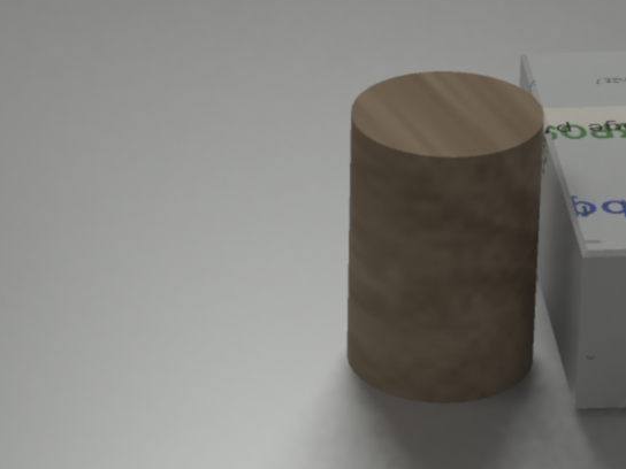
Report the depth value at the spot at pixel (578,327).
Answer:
around 543 mm
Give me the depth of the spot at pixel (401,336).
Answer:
around 548 mm
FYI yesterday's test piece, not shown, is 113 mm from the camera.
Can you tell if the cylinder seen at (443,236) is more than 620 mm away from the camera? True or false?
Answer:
false
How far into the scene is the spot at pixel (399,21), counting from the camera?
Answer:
around 677 mm
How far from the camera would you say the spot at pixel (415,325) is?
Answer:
around 546 mm
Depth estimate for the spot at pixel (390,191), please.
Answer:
around 537 mm
